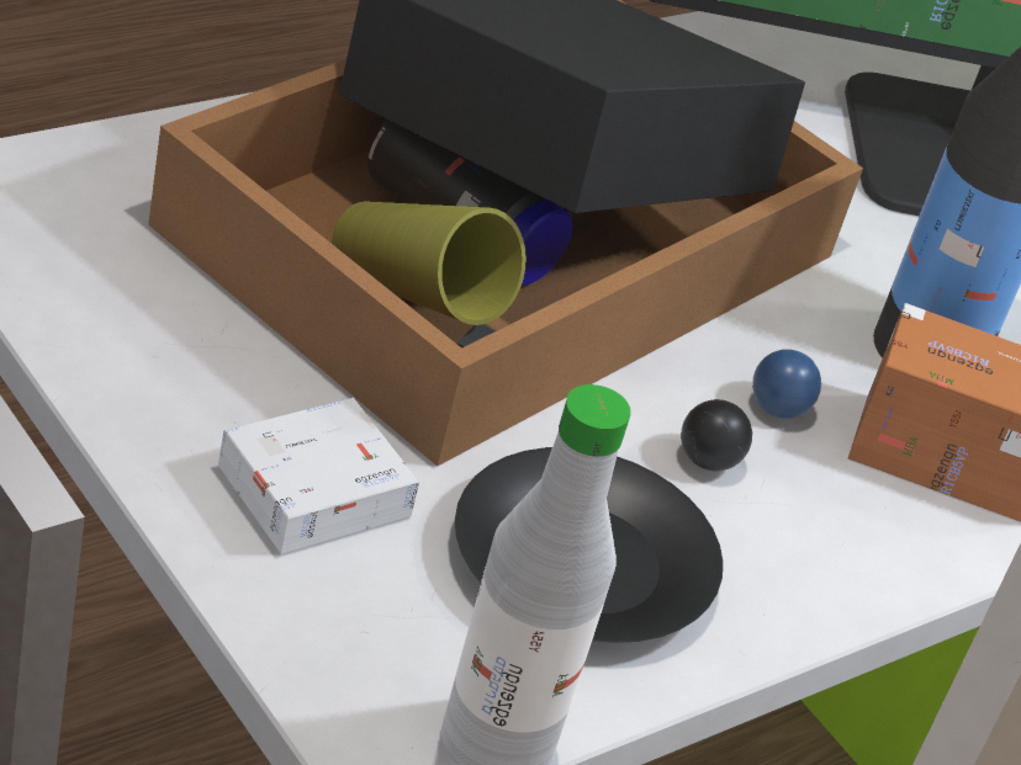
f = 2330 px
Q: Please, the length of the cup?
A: approx. 12.1 centimeters
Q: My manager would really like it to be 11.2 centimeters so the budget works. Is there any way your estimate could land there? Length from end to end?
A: approx. 12.1 centimeters
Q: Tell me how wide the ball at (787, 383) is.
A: approx. 4.1 centimeters
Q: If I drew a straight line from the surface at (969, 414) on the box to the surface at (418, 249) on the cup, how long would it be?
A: approx. 34.2 centimeters
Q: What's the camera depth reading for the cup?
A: approx. 136 centimeters
